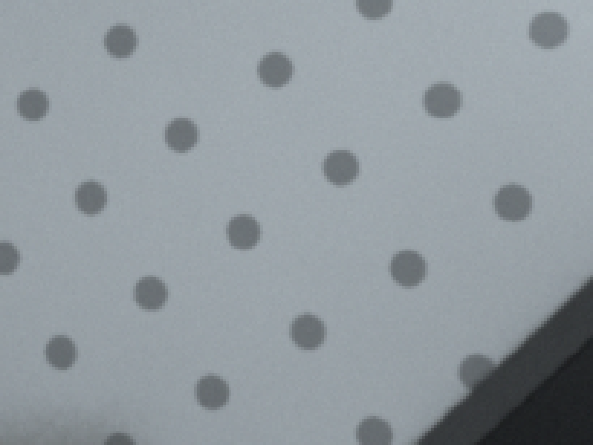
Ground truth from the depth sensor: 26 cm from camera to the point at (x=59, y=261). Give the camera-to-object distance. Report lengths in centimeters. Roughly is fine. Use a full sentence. The camera sees the point at (x=59, y=261) at a depth of 26 cm.
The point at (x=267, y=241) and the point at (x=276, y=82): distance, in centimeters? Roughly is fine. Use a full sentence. Measured point to point, the point at (x=267, y=241) and the point at (x=276, y=82) are 4 cm apart.
